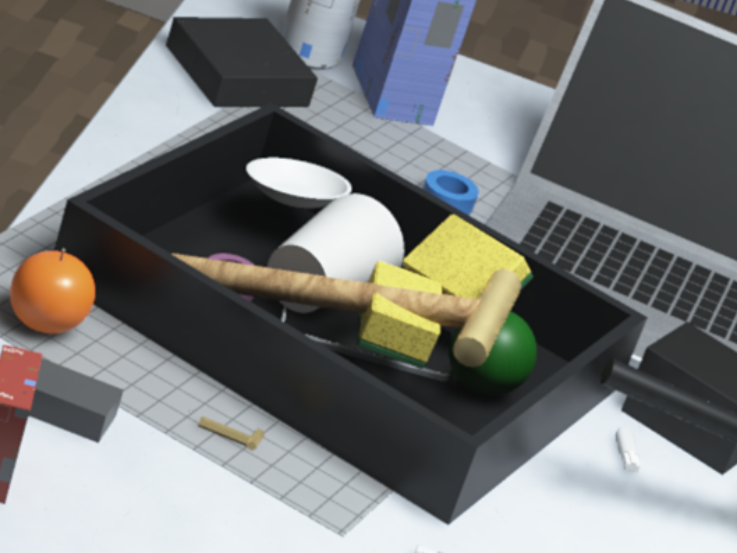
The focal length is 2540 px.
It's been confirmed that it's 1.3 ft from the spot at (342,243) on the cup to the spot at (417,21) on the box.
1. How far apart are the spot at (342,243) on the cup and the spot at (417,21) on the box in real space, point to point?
1.3 ft.
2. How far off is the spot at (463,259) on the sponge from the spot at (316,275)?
0.4 ft.
